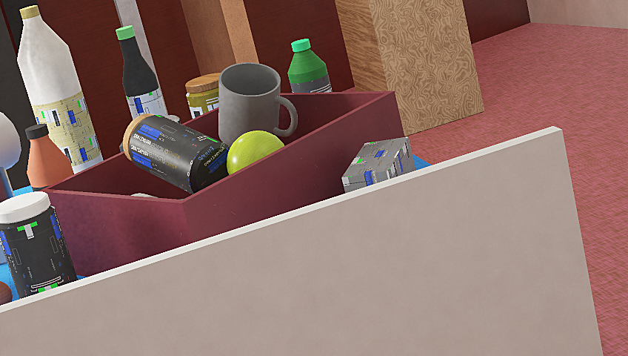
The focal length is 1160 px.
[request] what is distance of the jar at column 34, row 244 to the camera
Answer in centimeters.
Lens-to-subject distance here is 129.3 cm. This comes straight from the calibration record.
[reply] 129.3 cm.
